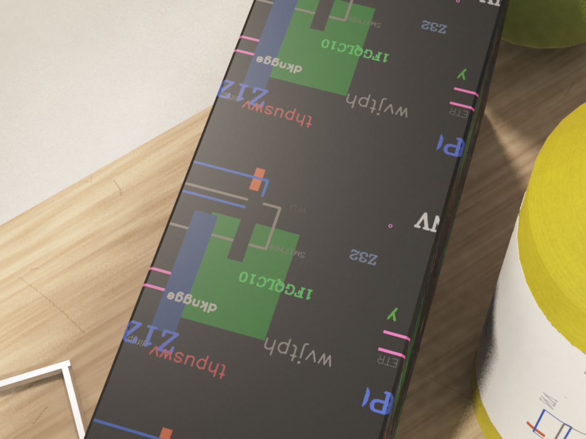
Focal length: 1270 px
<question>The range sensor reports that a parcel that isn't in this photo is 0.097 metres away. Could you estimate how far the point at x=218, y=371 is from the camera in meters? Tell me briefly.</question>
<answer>About 0.272 metres from the camera.</answer>
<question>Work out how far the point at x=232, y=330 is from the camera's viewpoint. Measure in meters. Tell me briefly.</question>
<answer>The point at x=232, y=330 sits about 0.277 metres away.</answer>
